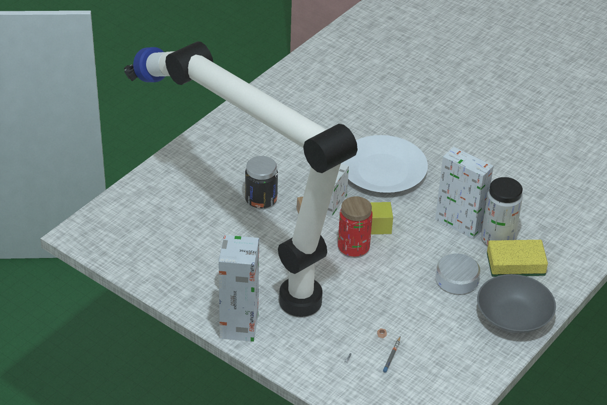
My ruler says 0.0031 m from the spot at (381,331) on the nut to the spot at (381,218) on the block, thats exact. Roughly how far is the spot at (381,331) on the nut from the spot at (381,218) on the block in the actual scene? It looks closer to 0.27 m, so I'd double-check that 0.0031 m.
